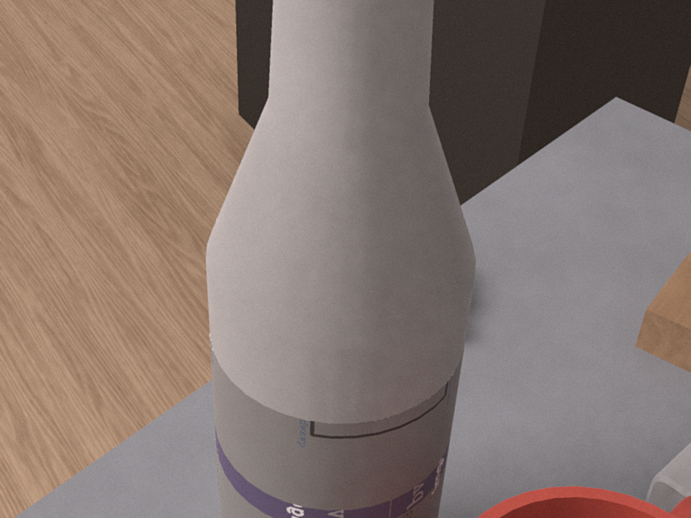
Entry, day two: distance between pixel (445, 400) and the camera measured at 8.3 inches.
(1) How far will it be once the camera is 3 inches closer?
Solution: 5.3 inches
